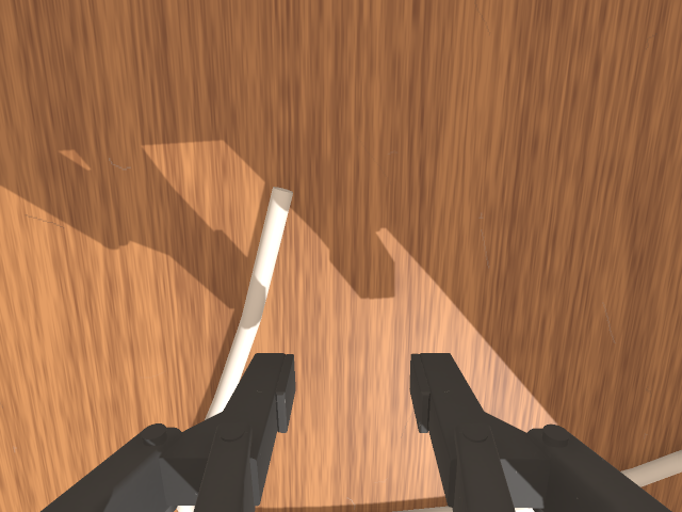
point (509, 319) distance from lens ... 142 mm.
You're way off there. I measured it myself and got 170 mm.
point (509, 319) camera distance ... 170 mm.
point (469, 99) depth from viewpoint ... 149 mm.
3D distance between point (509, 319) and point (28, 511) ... 215 mm.
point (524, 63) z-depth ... 146 mm.
